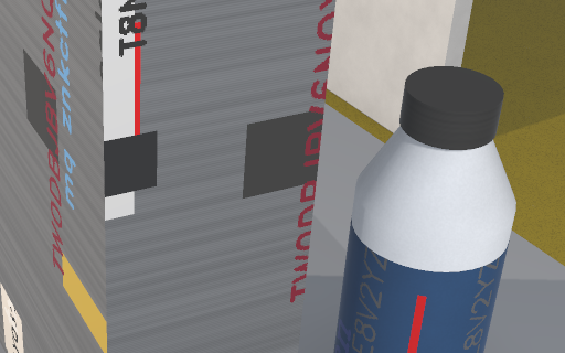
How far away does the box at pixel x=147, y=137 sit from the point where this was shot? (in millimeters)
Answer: 286 millimetres
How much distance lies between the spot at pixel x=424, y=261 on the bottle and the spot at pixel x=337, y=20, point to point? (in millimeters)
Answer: 1545 millimetres
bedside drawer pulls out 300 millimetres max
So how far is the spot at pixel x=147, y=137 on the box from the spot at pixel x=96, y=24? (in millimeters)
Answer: 32 millimetres
